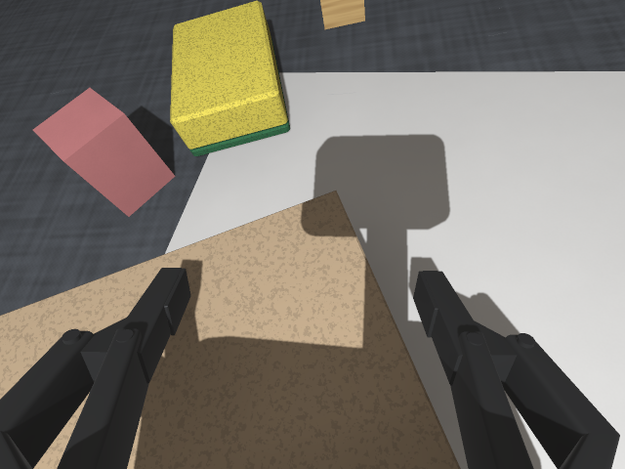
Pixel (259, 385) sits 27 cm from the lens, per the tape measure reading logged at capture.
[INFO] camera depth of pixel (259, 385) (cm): 27
